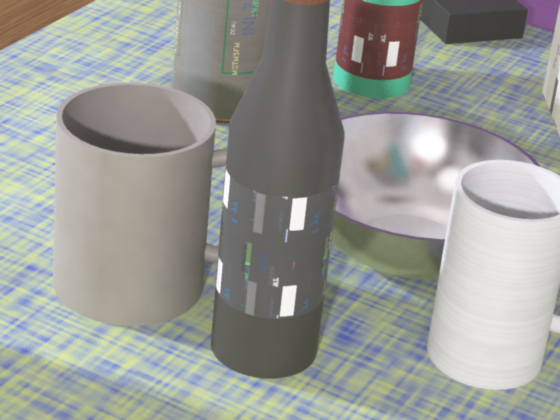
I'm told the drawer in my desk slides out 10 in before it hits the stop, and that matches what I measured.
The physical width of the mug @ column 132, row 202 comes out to 3 in.
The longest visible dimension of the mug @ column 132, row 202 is 5 in.
